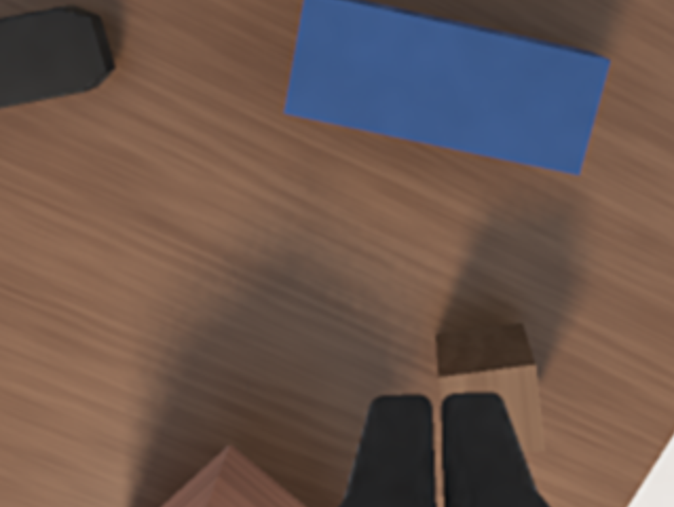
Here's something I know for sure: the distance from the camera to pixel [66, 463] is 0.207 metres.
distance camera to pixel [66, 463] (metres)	0.207
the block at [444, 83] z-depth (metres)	0.153
